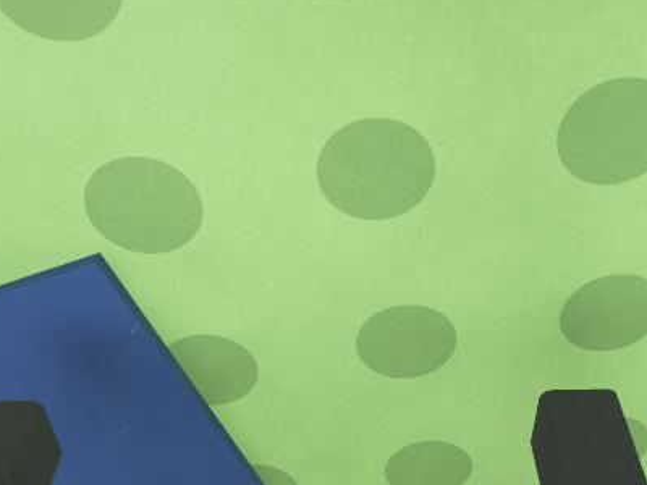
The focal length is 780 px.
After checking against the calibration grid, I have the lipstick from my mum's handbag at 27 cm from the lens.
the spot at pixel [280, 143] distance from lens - 11.5 cm
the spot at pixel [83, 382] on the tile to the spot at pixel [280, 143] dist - 6 cm
